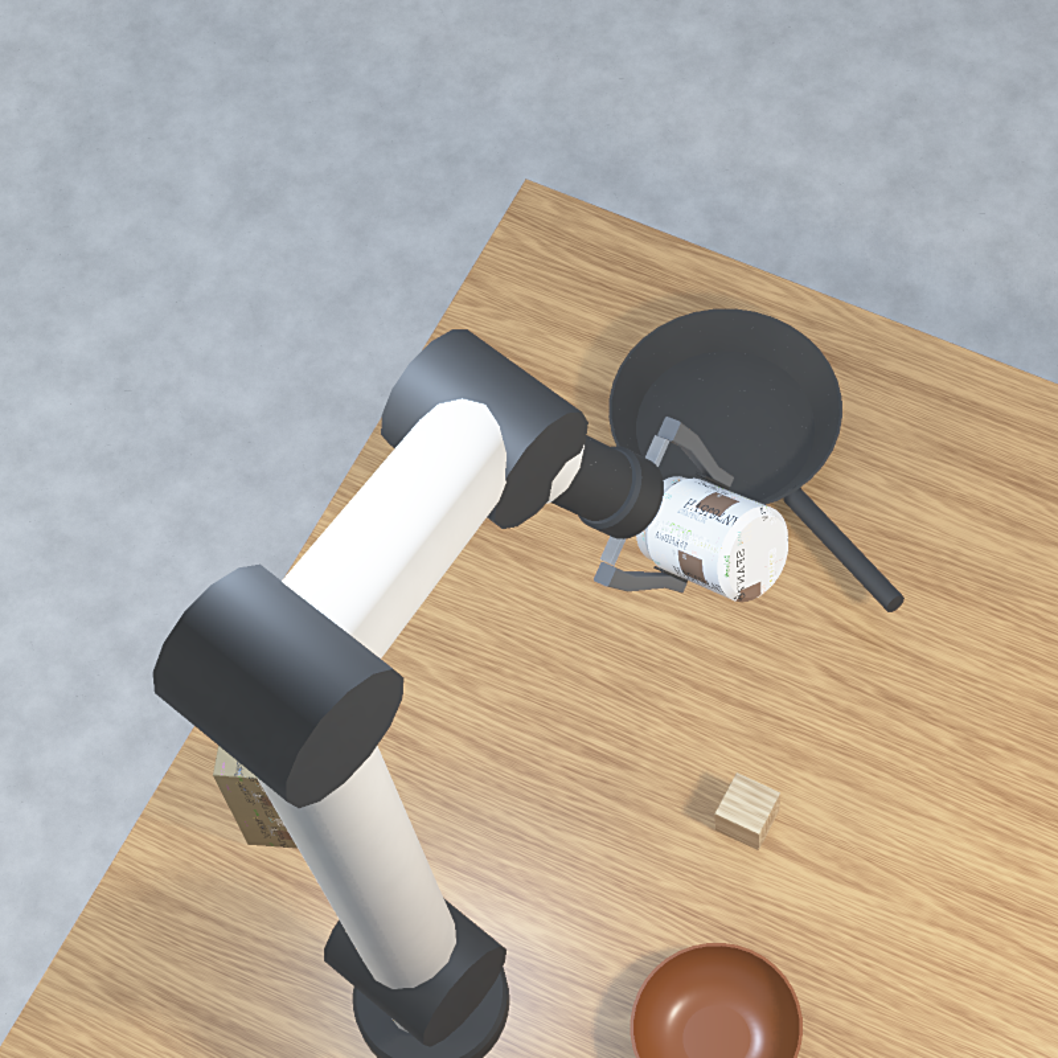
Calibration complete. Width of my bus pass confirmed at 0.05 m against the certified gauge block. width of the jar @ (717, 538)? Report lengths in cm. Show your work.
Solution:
Distance ≈ 208.0 cm
Endpoints: (659, 513), (782, 567)
Apparent span = √((782 - 659)² + (567 - 513)²) = 134 px
Focal length ≈ 2450 px
Real span = distance · apparent span / focal length = 208.0 · 134 / 2450 = 11.4 cm
